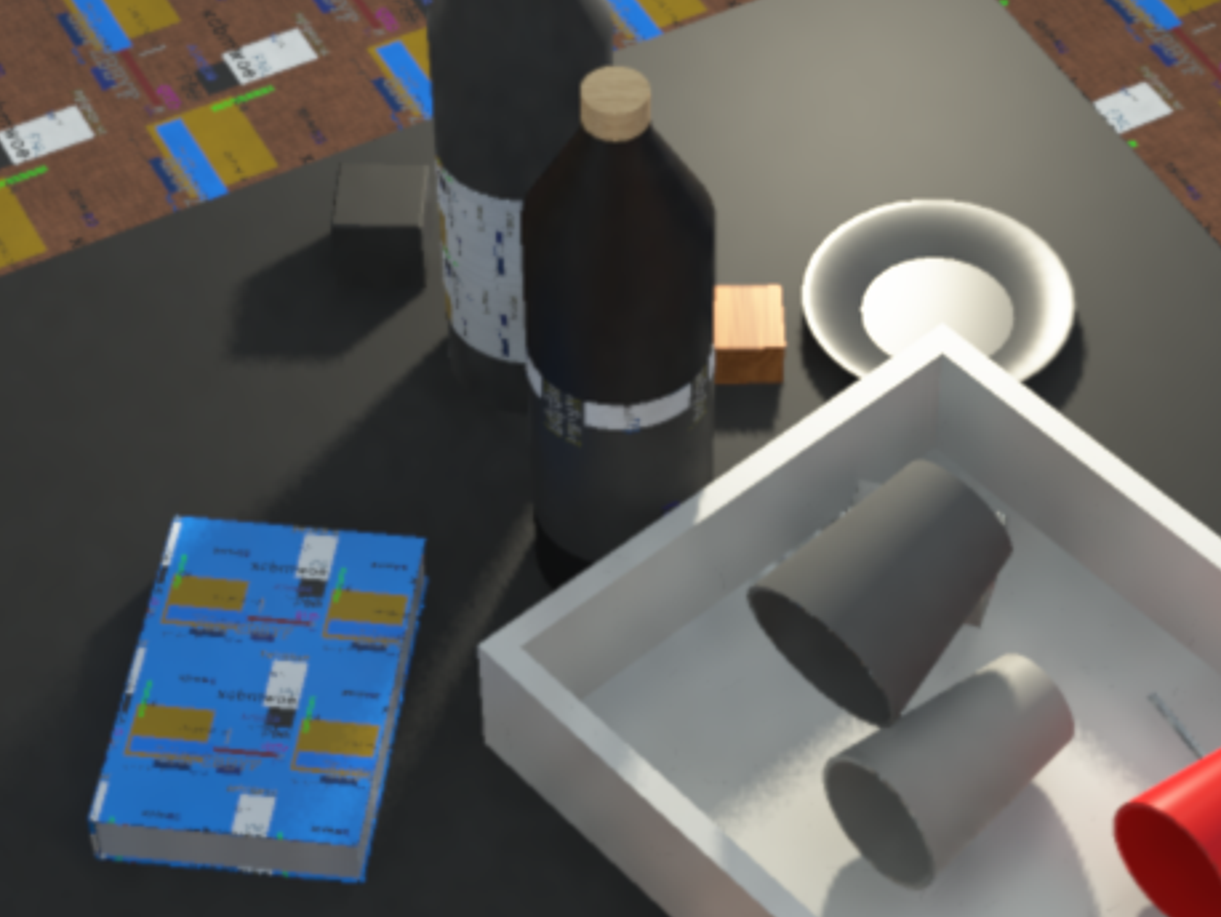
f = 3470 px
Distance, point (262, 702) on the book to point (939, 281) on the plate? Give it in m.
0.45

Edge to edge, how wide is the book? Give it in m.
0.13

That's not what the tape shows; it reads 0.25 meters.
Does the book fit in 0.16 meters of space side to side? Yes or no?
no

